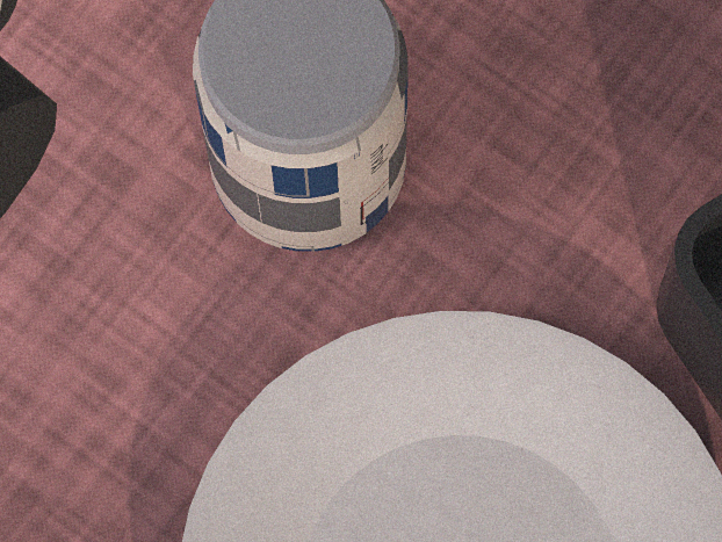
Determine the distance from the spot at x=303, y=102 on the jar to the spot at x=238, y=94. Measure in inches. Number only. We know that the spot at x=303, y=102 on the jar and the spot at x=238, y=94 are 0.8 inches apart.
0.8
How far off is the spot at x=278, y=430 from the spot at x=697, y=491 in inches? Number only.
5.5
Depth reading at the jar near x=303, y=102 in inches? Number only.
35
